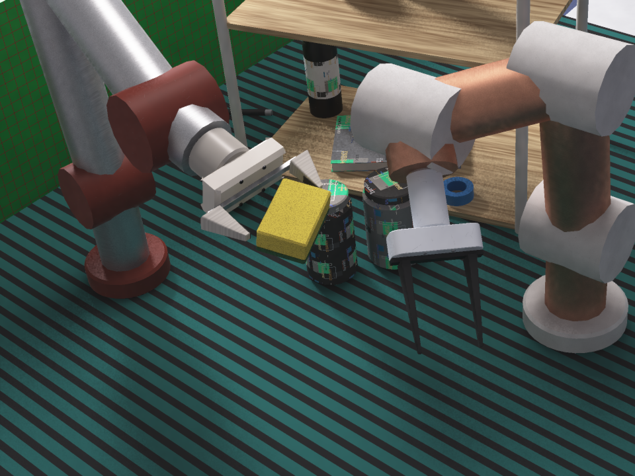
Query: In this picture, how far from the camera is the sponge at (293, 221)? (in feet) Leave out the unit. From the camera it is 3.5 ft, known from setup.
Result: 3.5
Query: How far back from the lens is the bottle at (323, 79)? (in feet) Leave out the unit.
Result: 5.7
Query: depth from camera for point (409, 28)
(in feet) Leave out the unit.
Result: 4.9
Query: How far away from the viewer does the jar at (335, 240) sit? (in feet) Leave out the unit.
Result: 4.7
